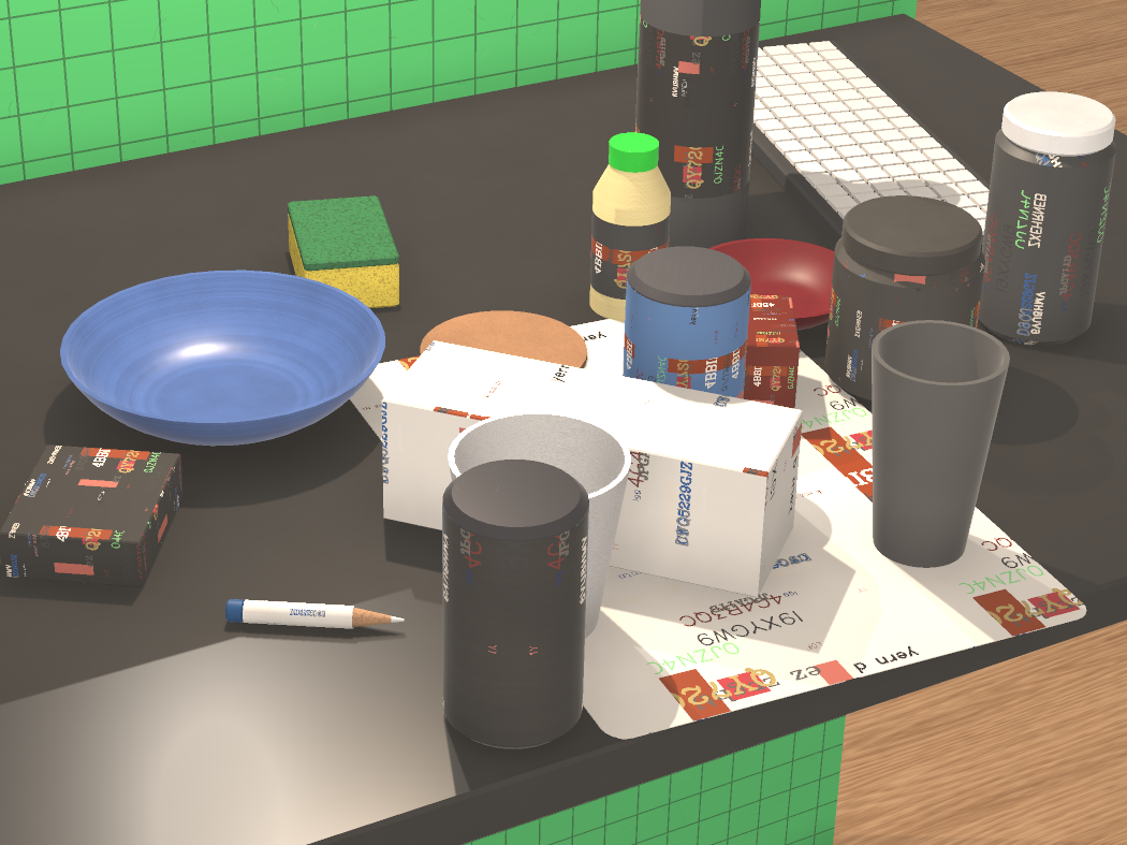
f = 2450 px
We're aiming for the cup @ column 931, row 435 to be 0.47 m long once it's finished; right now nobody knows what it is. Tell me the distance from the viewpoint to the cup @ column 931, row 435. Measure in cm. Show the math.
Actual size ≈ 12.7 cm
Edge pixels: (940, 321), (940, 566)
Apparent size = 566 − 321 = 245 px
Depth = focal length × actual size ÷ apparent size = 2450 × 12.7 ÷ 245 = 127.0 cm
